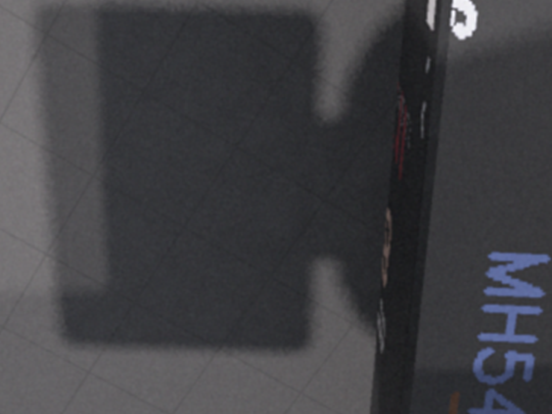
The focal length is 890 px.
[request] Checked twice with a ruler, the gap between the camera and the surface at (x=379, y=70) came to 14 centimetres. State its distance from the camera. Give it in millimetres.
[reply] 140mm
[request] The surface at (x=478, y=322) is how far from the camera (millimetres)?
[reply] 112mm
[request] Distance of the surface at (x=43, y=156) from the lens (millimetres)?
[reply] 149mm
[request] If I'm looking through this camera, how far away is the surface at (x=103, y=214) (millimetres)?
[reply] 153mm
